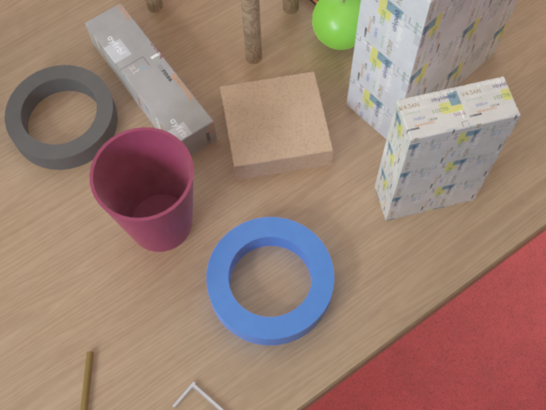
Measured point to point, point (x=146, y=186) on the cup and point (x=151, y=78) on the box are 112 mm apart.
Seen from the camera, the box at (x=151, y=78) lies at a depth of 764 mm.
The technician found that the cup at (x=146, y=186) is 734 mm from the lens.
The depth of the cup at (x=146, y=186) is 734 mm.
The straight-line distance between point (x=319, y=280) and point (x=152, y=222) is 162 mm.
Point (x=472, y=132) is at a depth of 606 mm.
